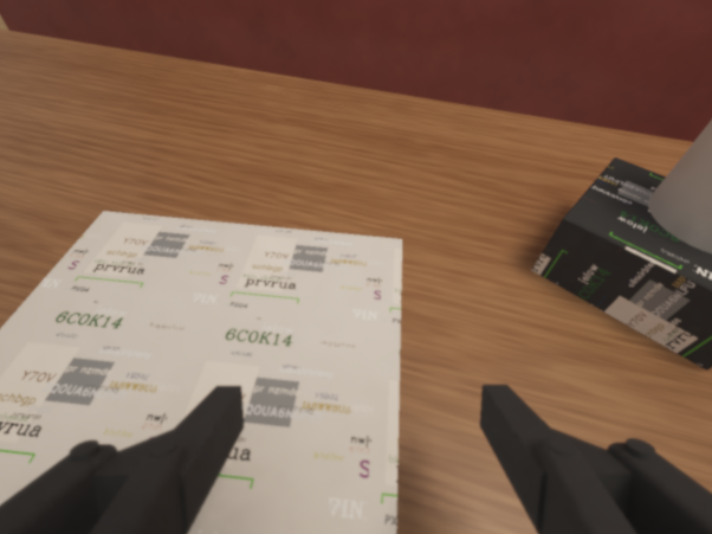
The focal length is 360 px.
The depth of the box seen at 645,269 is 16 centimeters.
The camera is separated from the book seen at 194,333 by 13.1 centimeters.
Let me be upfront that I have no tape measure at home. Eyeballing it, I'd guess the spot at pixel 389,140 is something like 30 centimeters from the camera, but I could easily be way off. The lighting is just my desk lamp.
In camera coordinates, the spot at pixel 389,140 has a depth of 29.2 centimeters.
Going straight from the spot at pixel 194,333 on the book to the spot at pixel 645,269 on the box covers 19.1 centimeters.
